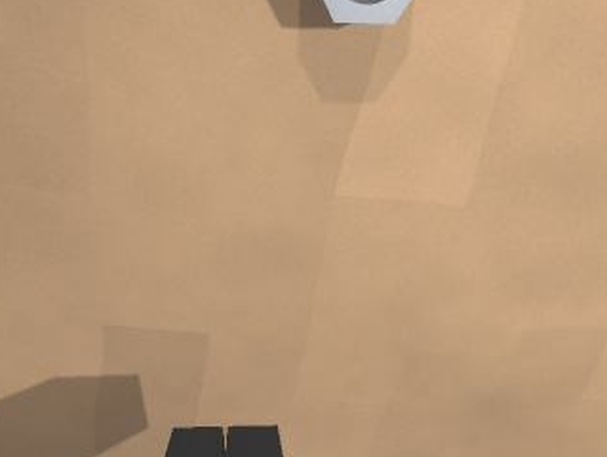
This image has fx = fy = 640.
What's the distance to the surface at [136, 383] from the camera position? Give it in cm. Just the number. 17.3
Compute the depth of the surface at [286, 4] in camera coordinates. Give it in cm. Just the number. 12.4
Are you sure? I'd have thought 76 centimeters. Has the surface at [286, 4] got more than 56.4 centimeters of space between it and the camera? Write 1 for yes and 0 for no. 0
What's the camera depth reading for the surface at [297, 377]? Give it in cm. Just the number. 17.7
